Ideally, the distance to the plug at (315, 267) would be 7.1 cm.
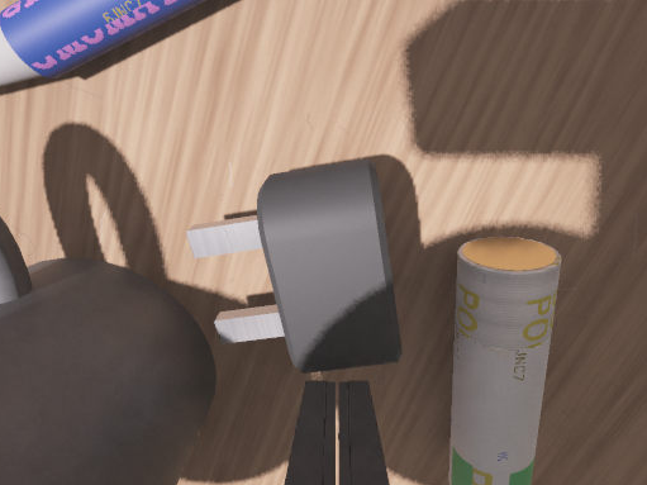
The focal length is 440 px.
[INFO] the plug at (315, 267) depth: 8.2 cm
